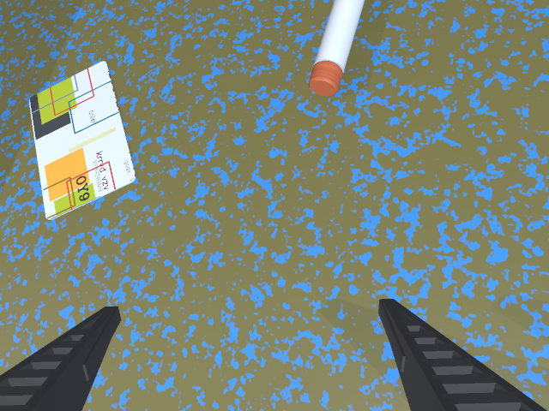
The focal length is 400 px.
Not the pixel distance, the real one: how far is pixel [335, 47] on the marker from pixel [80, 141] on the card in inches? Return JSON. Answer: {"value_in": 5.8}
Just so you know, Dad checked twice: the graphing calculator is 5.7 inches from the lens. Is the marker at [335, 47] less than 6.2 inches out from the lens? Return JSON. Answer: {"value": false}
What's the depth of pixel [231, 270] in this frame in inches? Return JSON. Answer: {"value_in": 7}
